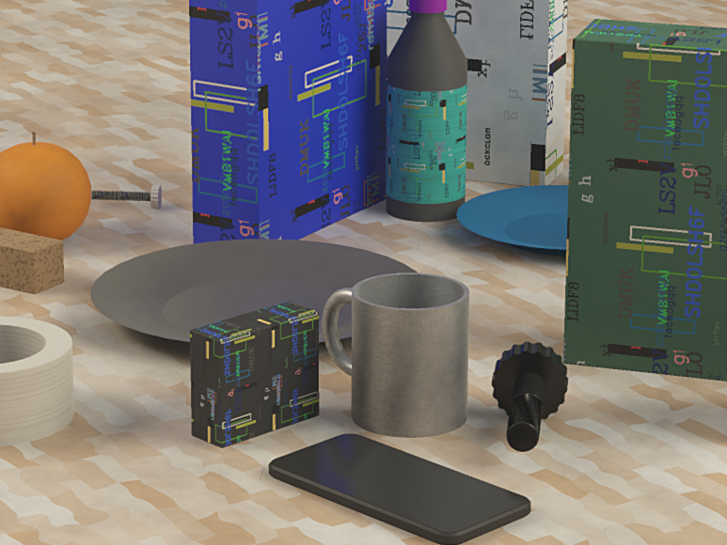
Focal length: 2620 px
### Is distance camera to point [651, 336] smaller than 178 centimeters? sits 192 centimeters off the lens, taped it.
no

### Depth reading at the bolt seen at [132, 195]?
232 centimeters

